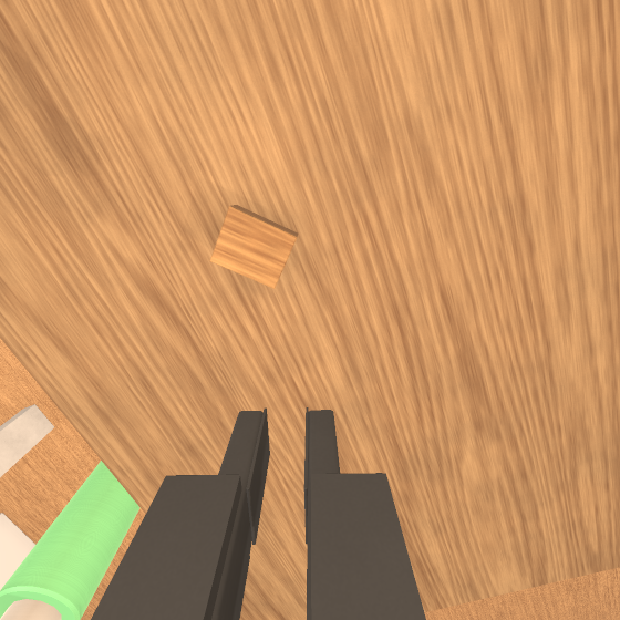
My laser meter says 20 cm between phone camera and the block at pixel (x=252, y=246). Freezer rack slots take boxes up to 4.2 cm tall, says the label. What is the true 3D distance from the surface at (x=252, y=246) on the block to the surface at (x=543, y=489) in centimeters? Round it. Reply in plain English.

It comes to 36 cm.

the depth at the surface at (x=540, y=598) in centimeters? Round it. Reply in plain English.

It's 193 cm away.

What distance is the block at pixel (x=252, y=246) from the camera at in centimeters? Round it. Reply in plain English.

The camera is 20 cm from the block at pixel (x=252, y=246).

